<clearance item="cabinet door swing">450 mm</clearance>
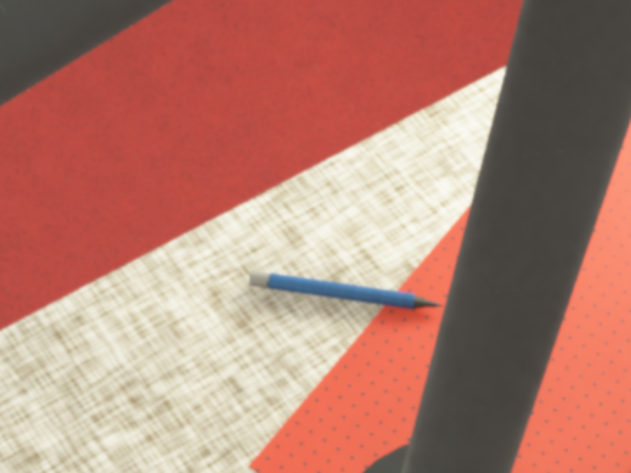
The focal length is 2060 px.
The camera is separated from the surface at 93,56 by 2833 mm.
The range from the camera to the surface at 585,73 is 865 mm.
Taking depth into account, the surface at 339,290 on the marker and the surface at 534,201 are 538 mm apart.
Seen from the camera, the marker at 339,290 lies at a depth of 1464 mm.
